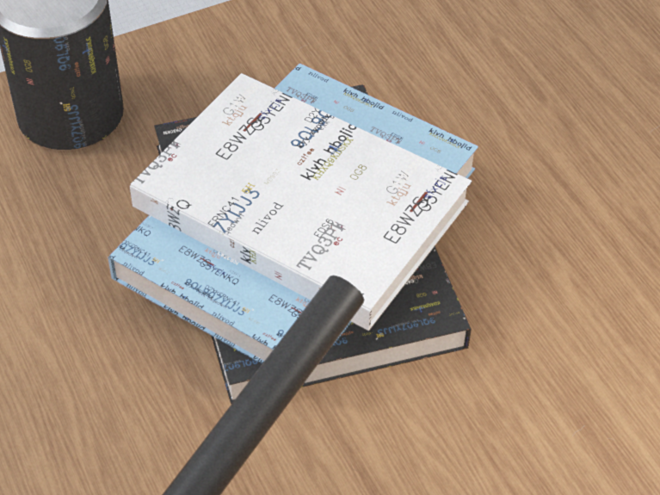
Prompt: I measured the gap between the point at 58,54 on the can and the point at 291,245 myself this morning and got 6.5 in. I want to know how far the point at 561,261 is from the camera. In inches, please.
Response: 28.3 in.

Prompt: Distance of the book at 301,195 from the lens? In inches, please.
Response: 26.7 in from the camera.

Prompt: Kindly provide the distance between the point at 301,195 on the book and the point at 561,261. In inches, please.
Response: Straight line: 5.8 in.

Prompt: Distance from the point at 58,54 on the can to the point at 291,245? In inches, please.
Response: Using the given value, 6.5 in.

